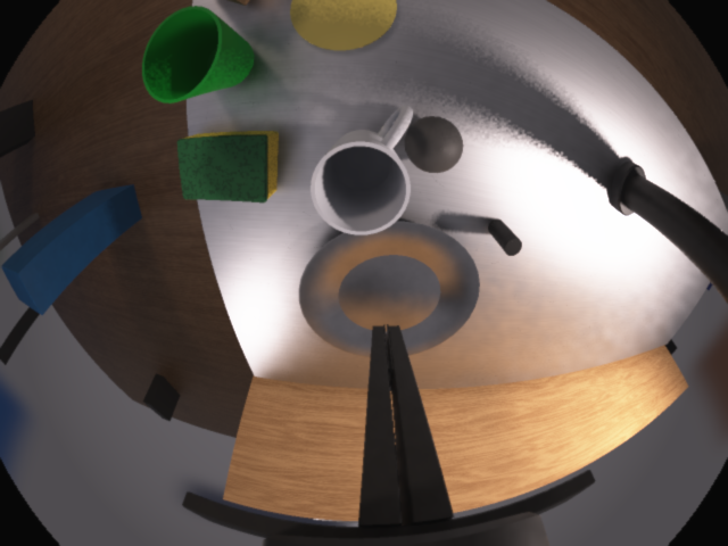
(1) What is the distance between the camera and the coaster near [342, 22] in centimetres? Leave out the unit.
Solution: 15.8
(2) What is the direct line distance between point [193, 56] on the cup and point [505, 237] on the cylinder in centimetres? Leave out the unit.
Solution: 39.3
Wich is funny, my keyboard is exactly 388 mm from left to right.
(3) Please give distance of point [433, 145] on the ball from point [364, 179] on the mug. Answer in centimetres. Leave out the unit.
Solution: 9.2
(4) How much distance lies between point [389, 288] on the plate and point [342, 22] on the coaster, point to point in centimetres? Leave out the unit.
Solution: 33.1
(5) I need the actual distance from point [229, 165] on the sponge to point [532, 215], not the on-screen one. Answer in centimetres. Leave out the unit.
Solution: 36.9
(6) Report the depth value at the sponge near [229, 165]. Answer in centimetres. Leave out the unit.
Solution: 21.3
